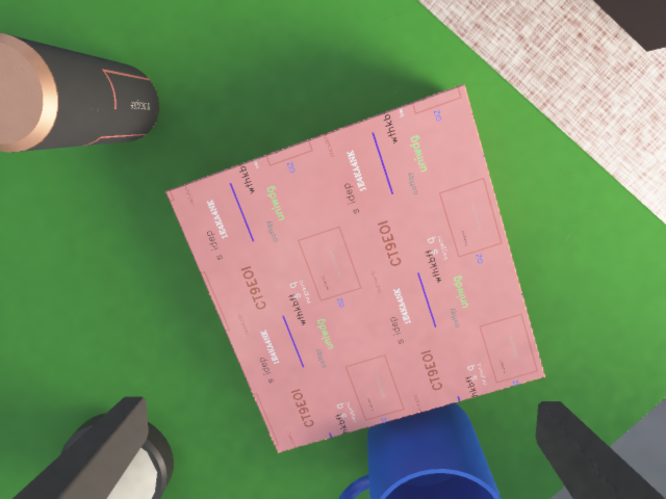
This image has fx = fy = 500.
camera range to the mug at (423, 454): 33.2 cm
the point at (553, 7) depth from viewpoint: 90.8 cm
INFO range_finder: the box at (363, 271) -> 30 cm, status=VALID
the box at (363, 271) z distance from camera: 30 cm
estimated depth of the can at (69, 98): 22.4 cm
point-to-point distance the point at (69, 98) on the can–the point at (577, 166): 29.9 cm
